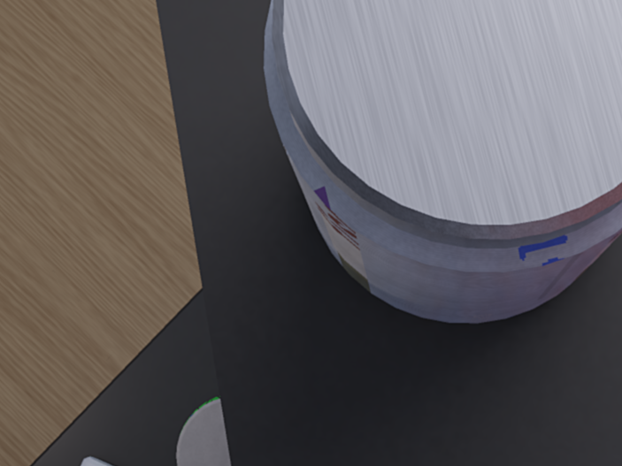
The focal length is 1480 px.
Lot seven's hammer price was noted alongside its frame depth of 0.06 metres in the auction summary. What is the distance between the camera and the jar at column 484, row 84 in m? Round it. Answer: Approximately 0.23 metres.
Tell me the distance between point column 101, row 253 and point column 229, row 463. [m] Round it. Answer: roughly 0.82 metres
